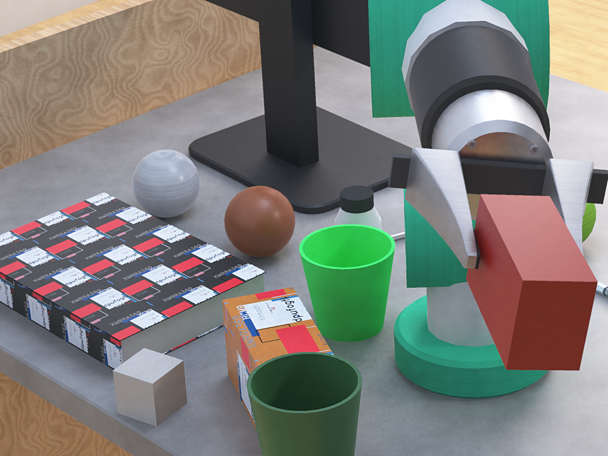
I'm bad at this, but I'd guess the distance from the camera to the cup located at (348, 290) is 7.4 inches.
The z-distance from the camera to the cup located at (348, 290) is 61.5 inches.
